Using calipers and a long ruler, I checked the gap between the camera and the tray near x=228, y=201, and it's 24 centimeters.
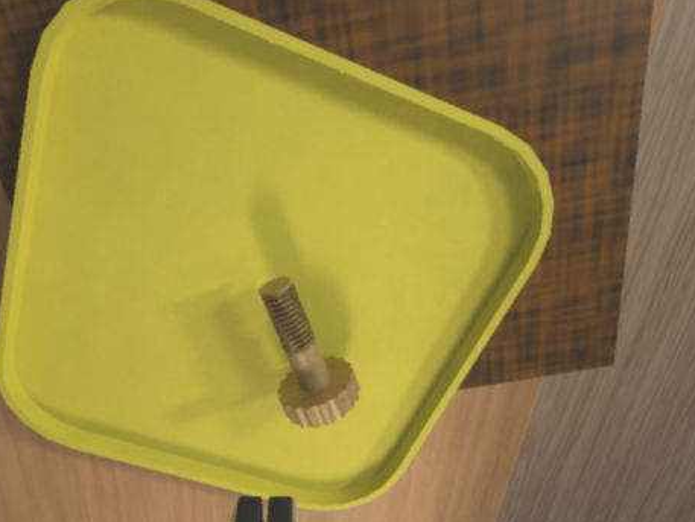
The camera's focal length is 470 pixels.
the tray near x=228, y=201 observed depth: 24 centimeters
